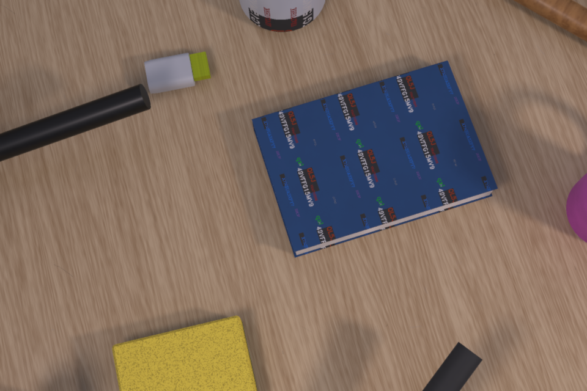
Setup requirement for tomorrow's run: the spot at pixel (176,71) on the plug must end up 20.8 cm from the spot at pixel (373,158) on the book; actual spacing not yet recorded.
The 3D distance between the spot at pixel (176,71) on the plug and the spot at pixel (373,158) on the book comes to 19 cm.
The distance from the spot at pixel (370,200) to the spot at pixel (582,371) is 22.1 cm.
